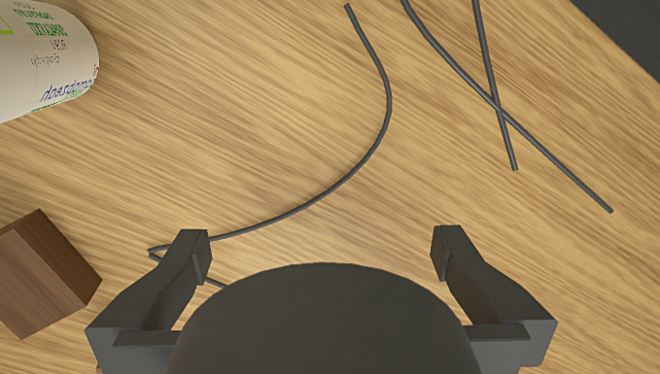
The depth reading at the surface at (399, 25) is 0.252 m.
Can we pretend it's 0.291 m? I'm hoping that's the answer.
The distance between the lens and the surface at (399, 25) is 0.252 m.
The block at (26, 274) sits 0.233 m from the camera.
